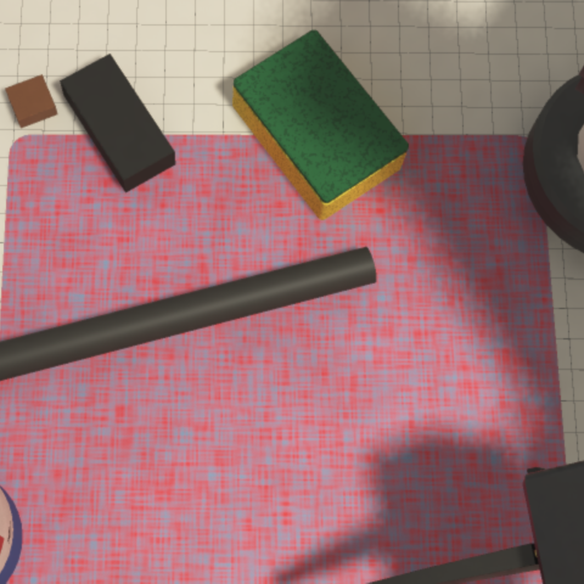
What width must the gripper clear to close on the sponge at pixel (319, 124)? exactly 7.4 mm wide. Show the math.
7.4 mm can't be right, so I'll go by the picture.
Depth ≈ 81.1 cm
Endpoints: (273, 158), (363, 89)
Size in the image = √((363 - 273)² + (158 - 89)²) = 113 px
Focal length ≈ 1220 px
Physical size = depth × size in the image / focal length = 81.1 × 113 / 1220 = 7.5 cm
